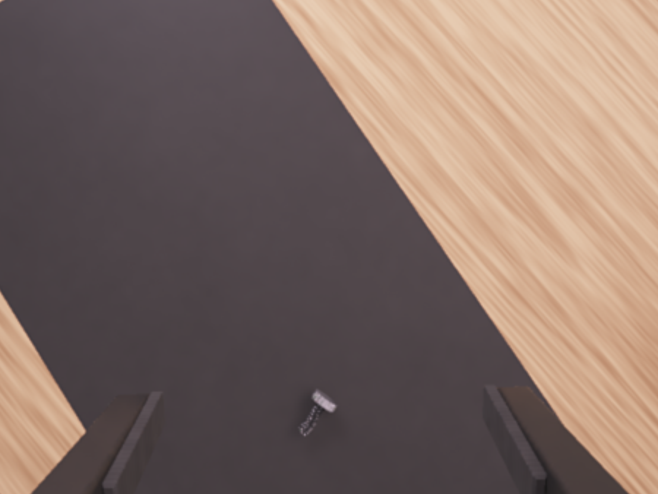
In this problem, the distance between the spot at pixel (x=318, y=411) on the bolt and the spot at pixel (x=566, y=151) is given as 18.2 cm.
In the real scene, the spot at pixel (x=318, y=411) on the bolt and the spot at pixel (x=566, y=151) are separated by 18.2 cm, point to point.
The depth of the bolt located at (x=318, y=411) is 29.6 cm.
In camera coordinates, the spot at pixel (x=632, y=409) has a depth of 30.9 cm.
